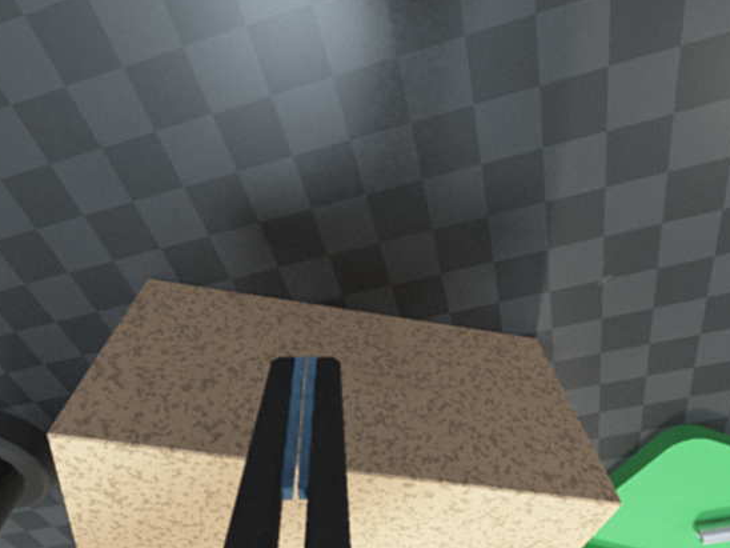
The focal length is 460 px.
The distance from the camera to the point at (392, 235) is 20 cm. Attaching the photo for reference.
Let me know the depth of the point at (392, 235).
20 cm
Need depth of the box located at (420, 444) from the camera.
Approx. 16.4 cm
